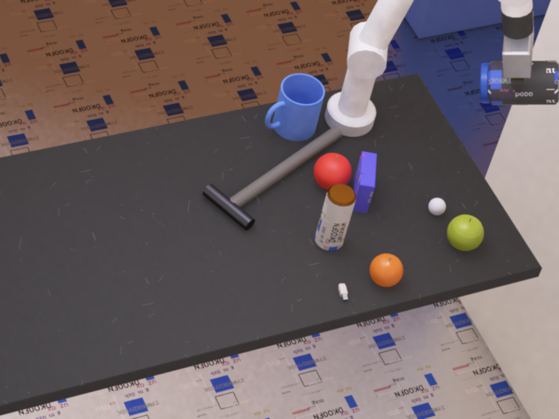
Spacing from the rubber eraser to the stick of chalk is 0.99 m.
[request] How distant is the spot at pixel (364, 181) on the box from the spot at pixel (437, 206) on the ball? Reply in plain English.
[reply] Straight-line distance, the spot at pixel (437, 206) on the ball to the spot at pixel (364, 181) on the box: 0.15 m.
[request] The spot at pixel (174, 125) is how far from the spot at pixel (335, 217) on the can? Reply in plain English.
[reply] Straight-line distance, the spot at pixel (335, 217) on the can to the spot at pixel (174, 125): 0.41 m.
